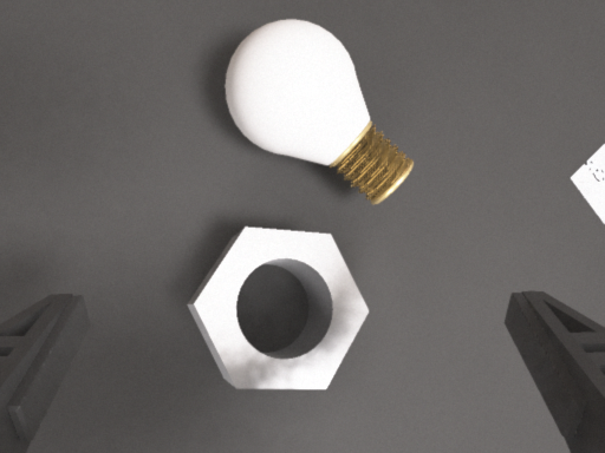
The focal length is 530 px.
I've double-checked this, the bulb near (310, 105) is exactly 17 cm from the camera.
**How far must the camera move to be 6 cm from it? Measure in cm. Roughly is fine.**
11 cm.

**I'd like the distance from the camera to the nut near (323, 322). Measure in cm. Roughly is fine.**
18 cm.

